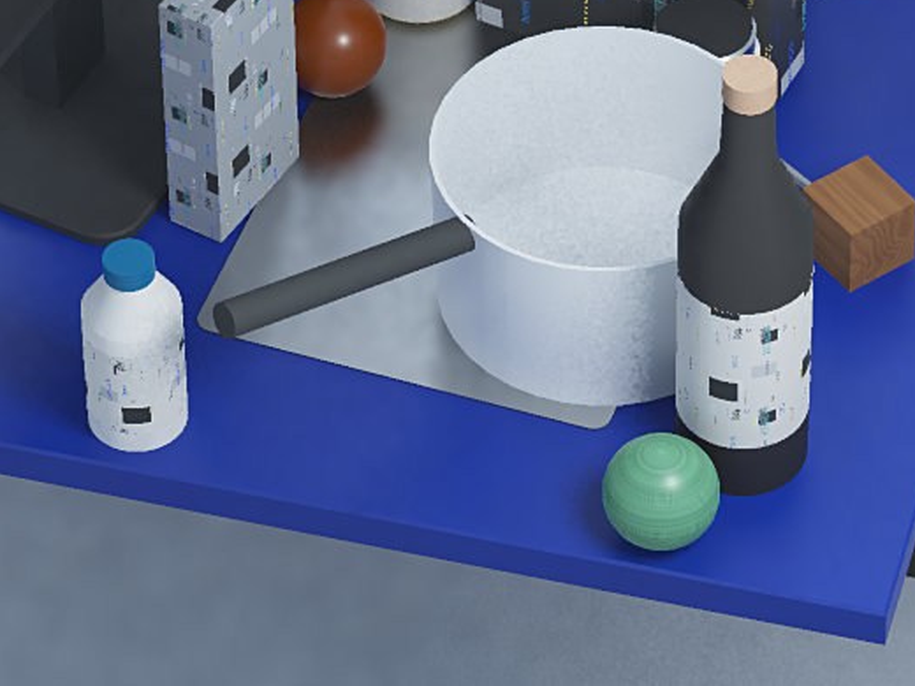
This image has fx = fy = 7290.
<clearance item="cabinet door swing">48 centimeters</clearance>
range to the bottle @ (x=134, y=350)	415 centimeters
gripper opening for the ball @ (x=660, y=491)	7 centimeters
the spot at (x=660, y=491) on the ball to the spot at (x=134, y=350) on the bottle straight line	31 centimeters
